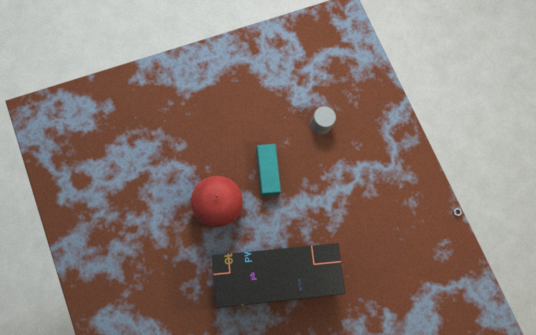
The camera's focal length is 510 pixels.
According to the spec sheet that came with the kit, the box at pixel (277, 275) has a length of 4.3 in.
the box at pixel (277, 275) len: 4.3 in
